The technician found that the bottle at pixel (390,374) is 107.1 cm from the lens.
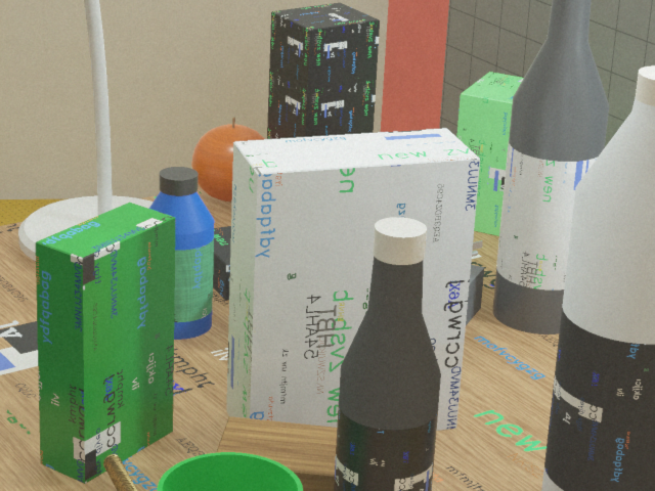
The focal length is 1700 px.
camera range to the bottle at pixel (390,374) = 107.1 cm
